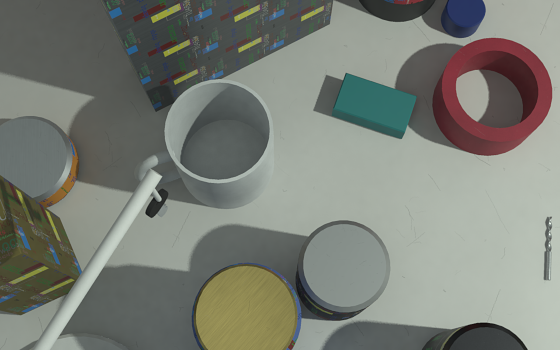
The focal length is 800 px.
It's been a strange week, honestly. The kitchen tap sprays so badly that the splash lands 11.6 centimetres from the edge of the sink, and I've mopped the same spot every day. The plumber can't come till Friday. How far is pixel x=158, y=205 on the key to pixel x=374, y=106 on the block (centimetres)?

29.8

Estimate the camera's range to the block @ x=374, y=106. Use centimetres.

75.8

